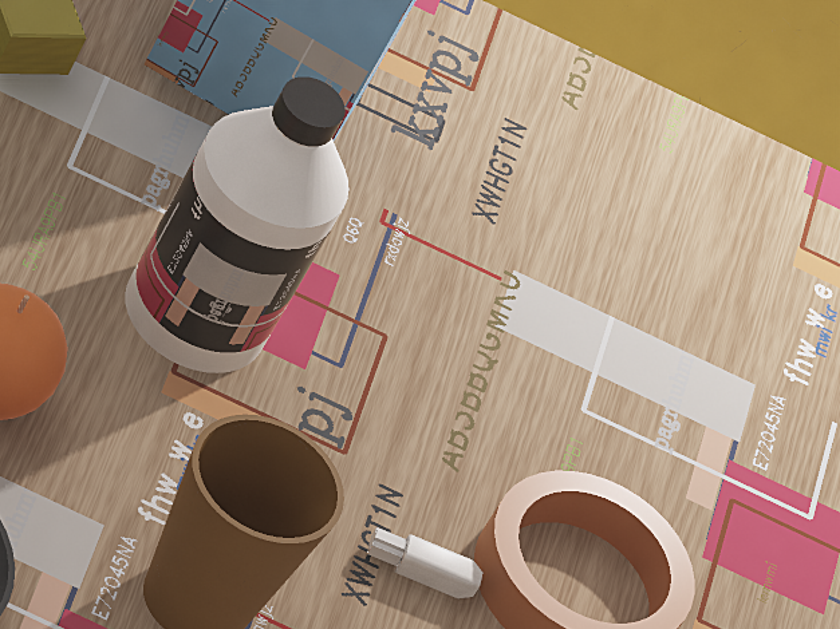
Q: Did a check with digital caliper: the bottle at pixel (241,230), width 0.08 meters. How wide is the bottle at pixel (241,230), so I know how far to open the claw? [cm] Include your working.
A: Actual size = 8.0 cm (from the question)
No estimate is needed, so the answer is 8.0 cm.
